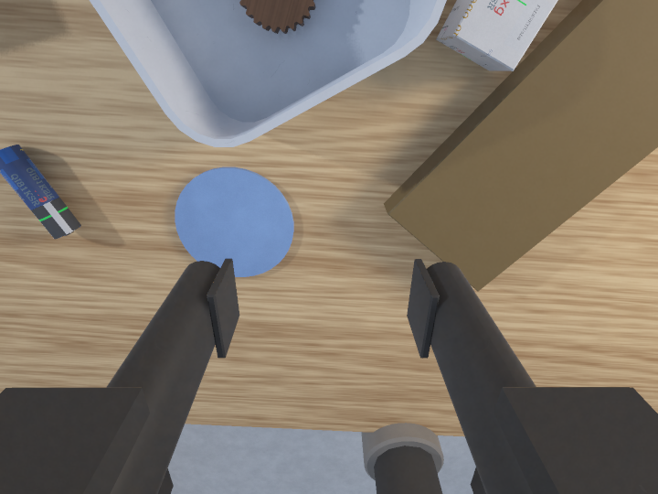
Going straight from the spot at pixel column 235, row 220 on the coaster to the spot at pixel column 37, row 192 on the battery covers 14 centimeters.
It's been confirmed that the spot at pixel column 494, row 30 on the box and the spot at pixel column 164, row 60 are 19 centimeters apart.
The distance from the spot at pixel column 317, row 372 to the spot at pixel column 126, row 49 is 31 centimeters.
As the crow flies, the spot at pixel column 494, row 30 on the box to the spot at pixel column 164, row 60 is 19 centimeters.
